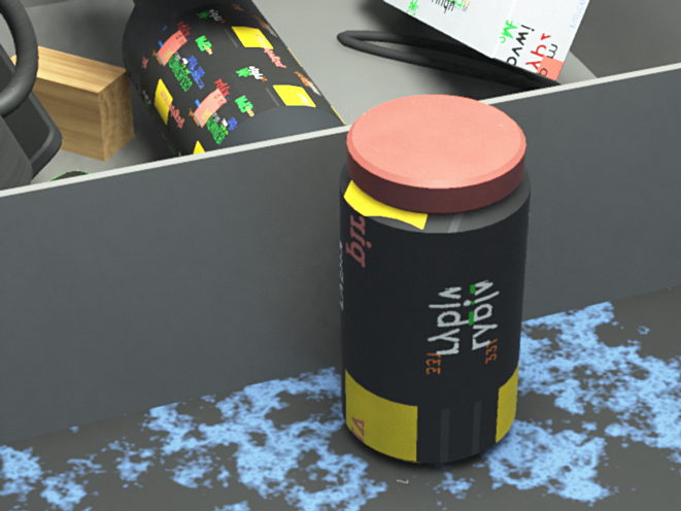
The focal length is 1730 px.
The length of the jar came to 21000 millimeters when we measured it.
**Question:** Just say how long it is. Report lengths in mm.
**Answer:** That 21000 millimeters doesn't fit this picture. I'd estimate 151 millimeters.

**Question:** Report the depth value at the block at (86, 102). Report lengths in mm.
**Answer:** 892 millimeters.

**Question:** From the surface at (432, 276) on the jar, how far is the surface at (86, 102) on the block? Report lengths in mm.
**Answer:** 306 millimeters.

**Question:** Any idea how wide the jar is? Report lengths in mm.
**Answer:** 73 millimeters.

